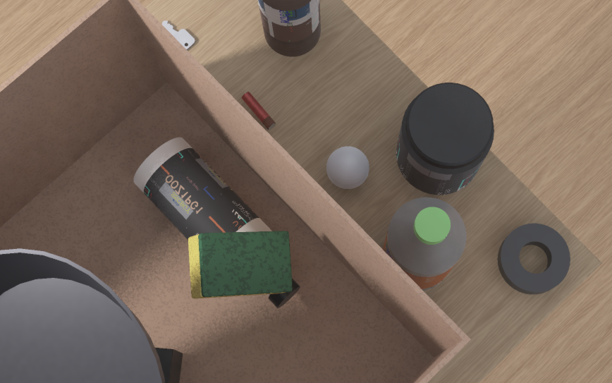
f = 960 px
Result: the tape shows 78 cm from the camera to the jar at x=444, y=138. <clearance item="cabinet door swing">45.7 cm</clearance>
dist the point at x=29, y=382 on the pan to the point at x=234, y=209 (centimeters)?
21.8 centimeters.
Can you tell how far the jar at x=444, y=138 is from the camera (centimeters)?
78 centimeters.
